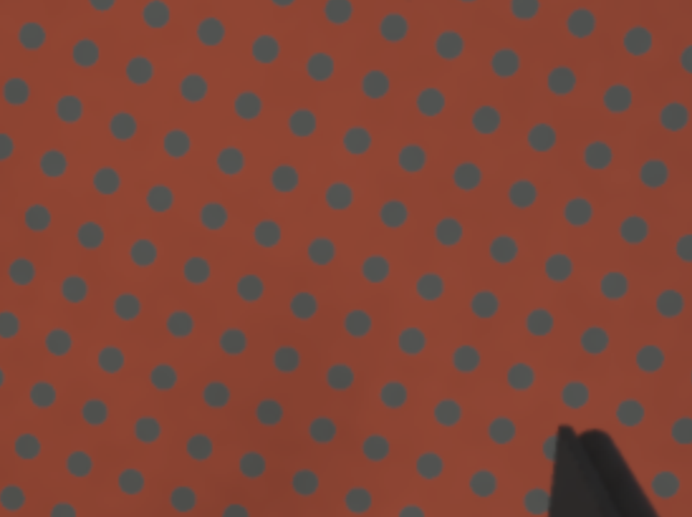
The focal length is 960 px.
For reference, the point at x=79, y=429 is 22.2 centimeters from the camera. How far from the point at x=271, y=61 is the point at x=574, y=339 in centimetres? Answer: 9.3
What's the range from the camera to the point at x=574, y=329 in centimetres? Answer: 21.9
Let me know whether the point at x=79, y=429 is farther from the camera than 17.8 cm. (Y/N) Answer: Y
